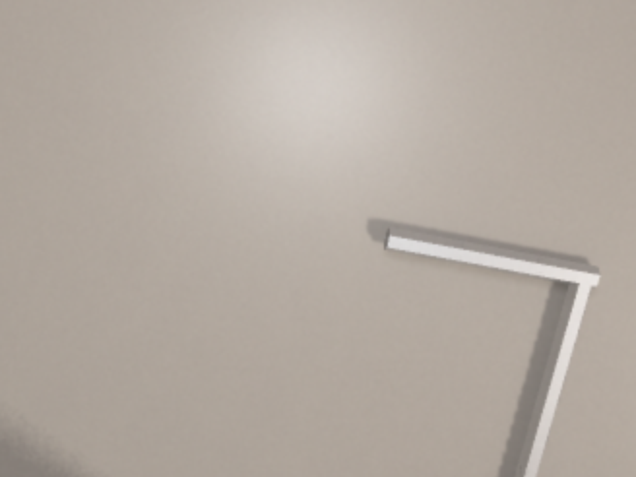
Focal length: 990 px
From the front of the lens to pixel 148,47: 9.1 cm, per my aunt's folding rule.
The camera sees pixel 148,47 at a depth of 9.1 cm.
